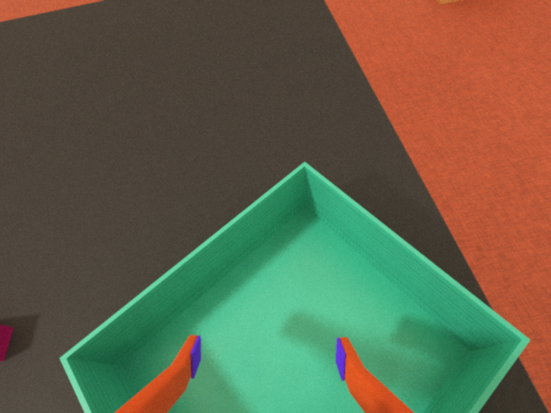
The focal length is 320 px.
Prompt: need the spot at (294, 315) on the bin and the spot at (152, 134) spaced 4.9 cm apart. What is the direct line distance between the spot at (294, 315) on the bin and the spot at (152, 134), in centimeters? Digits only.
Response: 23.3

